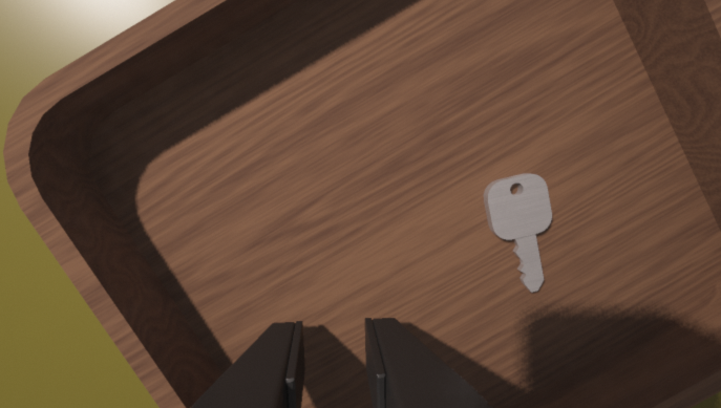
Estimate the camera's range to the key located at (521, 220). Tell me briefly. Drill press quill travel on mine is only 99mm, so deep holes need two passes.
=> Around 112mm.
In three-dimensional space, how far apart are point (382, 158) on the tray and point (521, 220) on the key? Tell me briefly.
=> About 46mm, straight-line.
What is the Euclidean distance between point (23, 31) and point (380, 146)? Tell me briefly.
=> Around 109mm, point to point.
